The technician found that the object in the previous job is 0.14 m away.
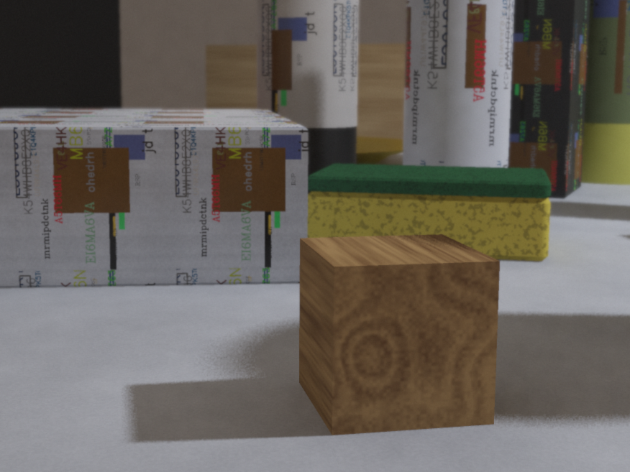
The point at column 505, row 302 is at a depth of 0.293 m.
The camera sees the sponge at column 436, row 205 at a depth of 0.363 m.
